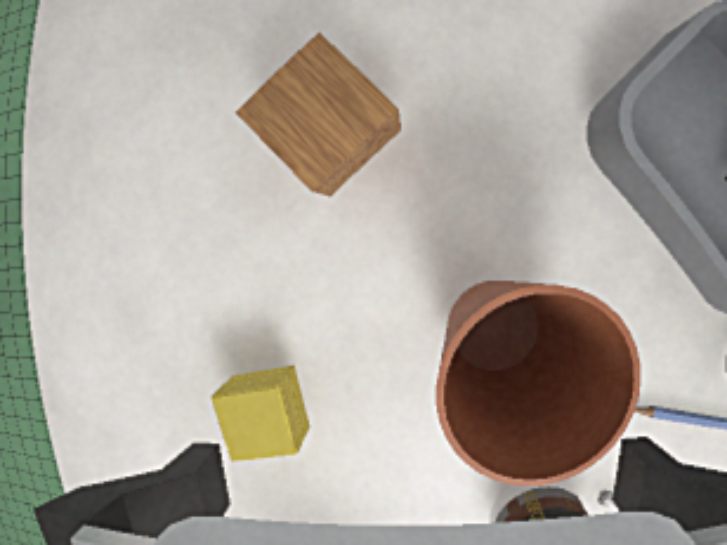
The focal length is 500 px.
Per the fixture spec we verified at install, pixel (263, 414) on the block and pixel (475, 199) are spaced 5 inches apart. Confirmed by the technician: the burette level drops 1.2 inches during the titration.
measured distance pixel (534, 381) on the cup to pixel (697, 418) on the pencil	4 inches
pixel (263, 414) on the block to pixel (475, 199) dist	5 inches
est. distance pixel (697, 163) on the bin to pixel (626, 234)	2.1 inches
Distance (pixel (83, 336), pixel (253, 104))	6.1 inches
